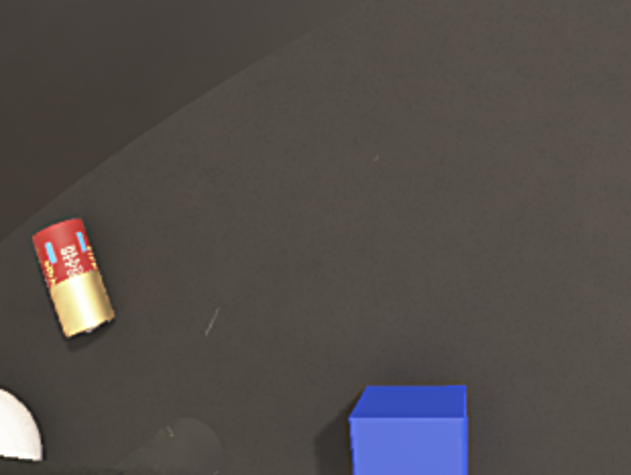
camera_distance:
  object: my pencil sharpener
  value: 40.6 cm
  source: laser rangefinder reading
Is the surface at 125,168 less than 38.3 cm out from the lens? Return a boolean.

true

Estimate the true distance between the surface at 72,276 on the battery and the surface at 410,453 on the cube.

Approximately 17.1 cm.

